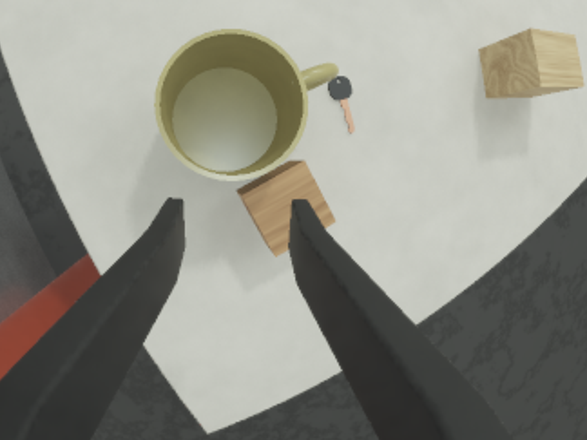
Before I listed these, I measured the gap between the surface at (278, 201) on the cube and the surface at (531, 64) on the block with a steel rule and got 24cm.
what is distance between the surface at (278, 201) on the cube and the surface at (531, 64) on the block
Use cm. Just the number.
24
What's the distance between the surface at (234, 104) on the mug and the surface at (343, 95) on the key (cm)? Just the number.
8.8
